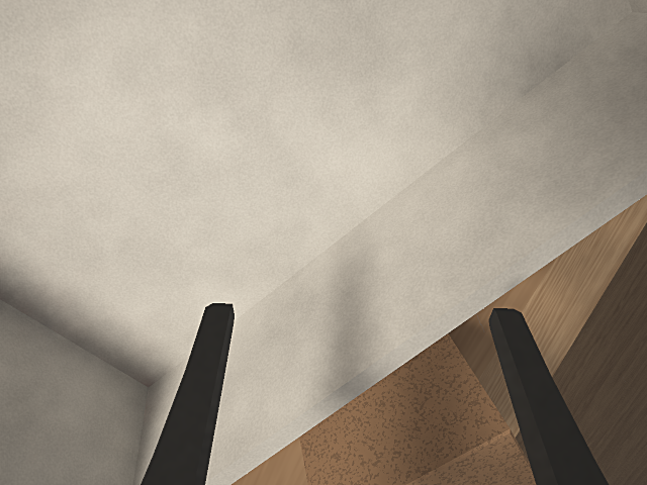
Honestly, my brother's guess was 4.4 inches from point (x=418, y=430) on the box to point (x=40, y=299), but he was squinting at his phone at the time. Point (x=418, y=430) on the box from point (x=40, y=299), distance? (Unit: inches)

5.9

